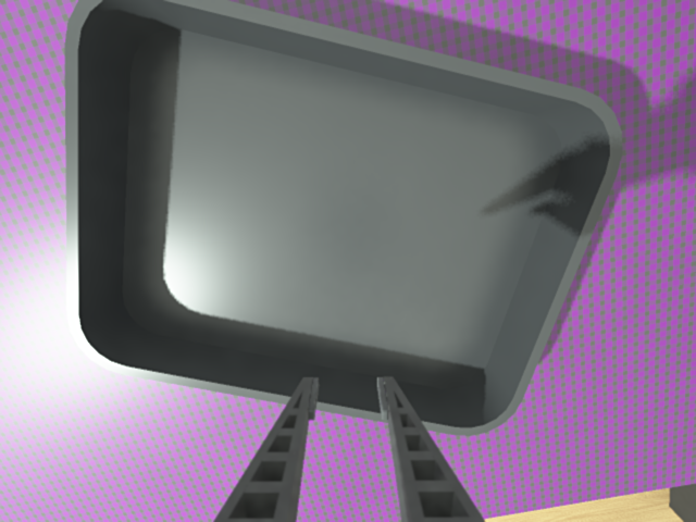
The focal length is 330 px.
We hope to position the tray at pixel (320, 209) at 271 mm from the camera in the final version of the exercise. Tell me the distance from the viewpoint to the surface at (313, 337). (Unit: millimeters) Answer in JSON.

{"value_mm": 265}

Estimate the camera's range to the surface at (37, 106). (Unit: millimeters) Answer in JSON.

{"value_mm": 222}

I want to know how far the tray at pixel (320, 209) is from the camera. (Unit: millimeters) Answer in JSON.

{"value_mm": 238}

